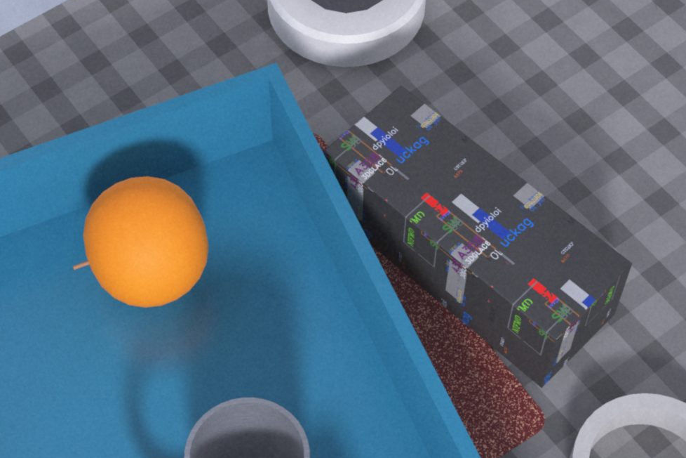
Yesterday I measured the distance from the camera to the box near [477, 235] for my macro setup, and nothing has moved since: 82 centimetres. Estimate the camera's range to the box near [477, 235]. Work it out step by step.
Depth = 82.0 cm (from the question)
Answer: 82.0 cm
